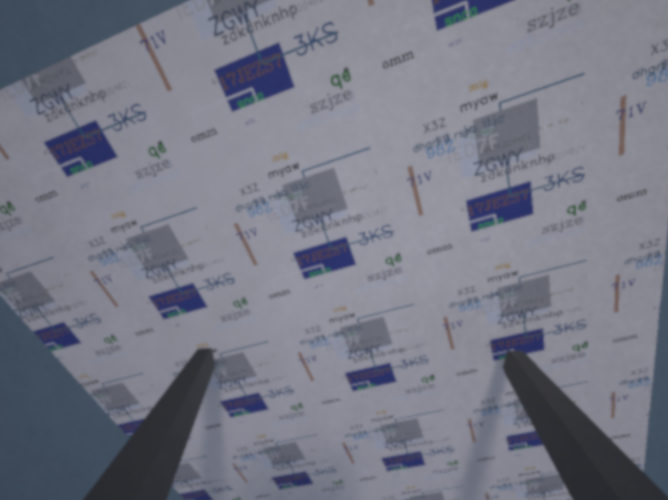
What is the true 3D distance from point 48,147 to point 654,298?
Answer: 18.8 centimeters
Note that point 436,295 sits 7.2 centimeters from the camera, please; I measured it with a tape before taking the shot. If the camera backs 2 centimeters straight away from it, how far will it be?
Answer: 9.2 centimeters
